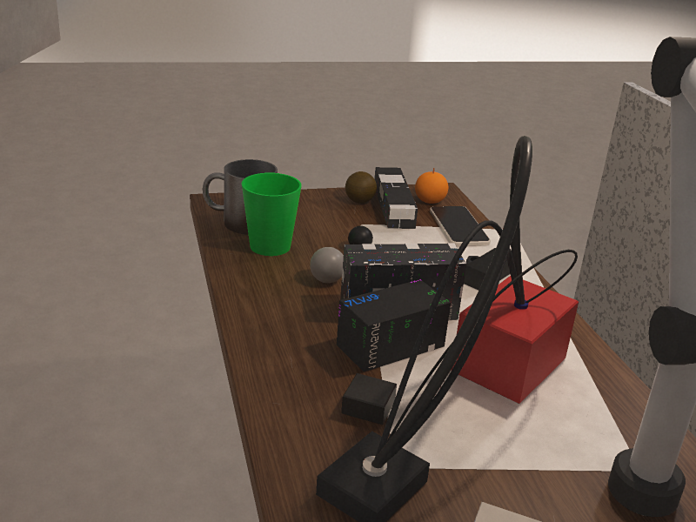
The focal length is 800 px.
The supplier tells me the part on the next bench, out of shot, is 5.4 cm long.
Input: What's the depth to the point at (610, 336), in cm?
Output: 167.3 cm
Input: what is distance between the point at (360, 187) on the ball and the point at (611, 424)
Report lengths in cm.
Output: 64 cm
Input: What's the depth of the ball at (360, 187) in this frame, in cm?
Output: 141.1 cm
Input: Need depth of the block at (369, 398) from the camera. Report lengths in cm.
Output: 90.4 cm
